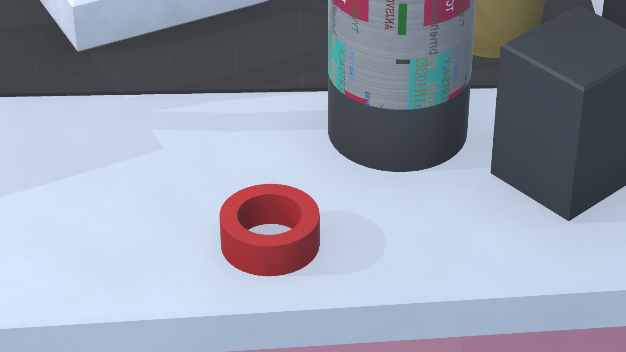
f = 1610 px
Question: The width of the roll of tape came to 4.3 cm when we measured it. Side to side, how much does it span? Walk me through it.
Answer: Real span = 4.3 cm, as given
No estimate is needed, so the answer is 4.3 cm.
